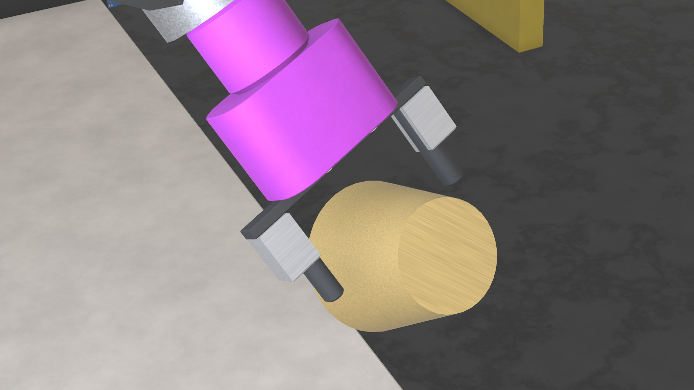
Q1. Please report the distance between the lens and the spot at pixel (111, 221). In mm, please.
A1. It's 1317 mm away.

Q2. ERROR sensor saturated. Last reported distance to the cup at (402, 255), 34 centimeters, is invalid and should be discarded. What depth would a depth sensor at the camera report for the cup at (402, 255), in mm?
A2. Somewhere near 616 mm.

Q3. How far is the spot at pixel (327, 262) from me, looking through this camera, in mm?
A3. 662 mm.

